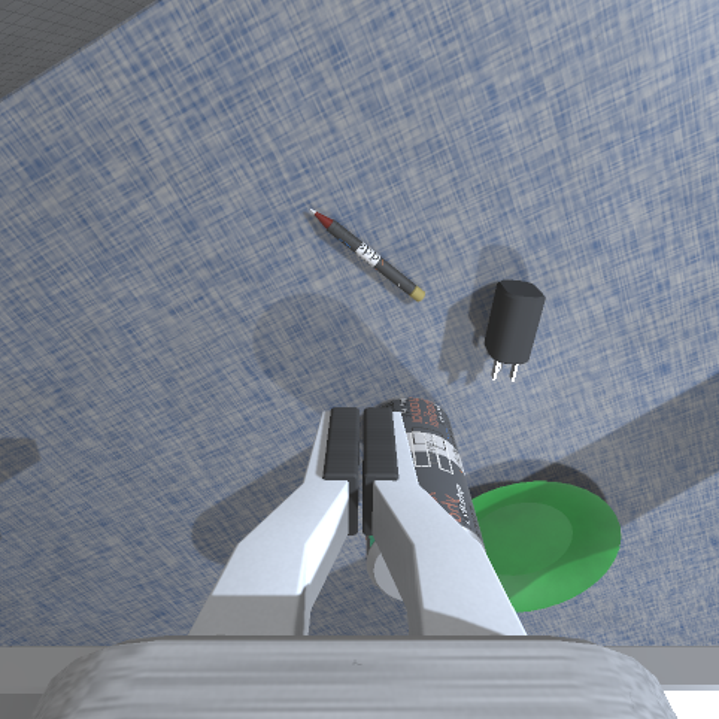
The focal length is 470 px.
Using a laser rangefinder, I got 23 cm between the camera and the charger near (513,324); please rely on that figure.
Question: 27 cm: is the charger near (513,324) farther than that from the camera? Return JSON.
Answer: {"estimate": false}

